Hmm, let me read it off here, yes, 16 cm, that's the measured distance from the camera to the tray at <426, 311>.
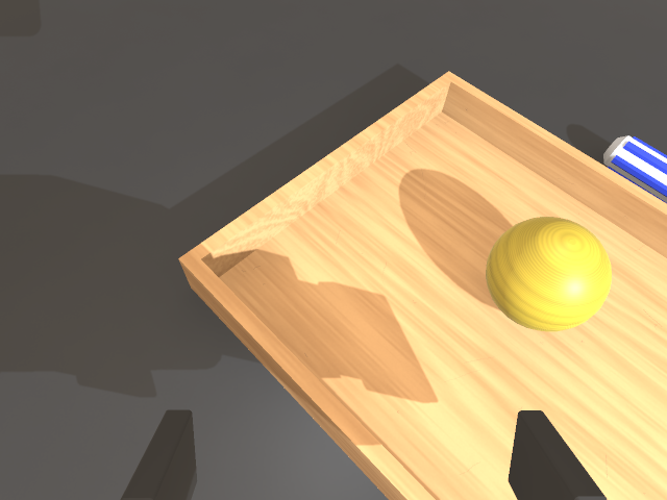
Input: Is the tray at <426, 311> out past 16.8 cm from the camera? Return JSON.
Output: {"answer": false}
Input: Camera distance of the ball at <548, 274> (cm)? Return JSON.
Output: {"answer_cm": 13.3}
